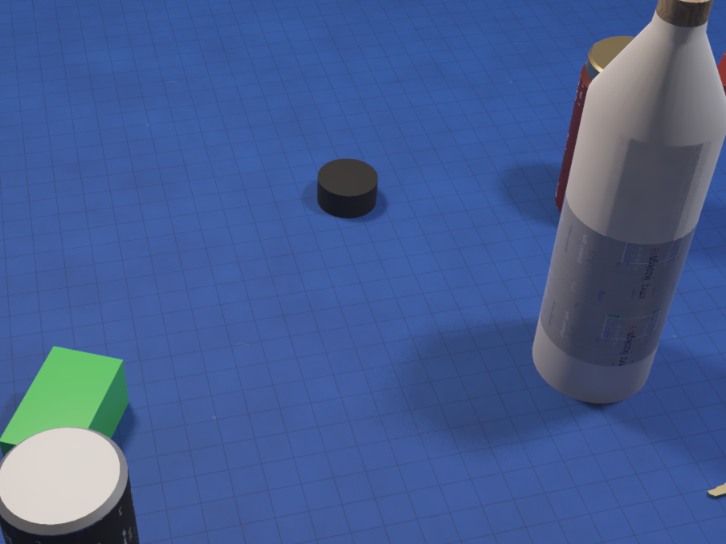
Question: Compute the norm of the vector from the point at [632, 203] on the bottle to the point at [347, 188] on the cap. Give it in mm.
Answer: 314 mm

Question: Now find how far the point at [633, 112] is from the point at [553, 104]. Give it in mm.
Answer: 441 mm

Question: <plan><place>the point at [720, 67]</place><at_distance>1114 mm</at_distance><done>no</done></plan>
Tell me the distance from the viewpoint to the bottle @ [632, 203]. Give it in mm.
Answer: 710 mm

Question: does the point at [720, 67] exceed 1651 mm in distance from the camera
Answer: No

